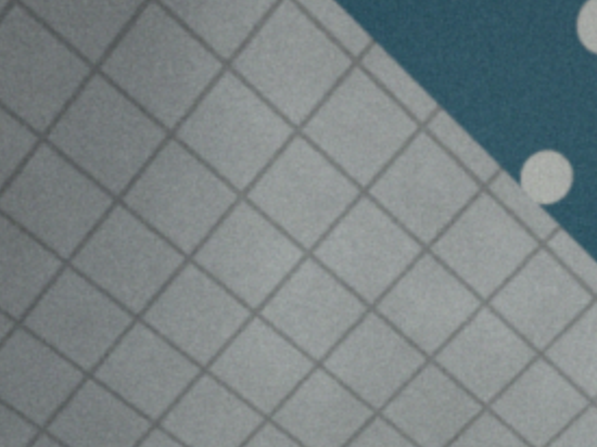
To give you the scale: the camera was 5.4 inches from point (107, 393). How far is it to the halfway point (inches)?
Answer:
2.7 inches.
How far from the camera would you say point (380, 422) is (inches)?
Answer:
5.1 inches.
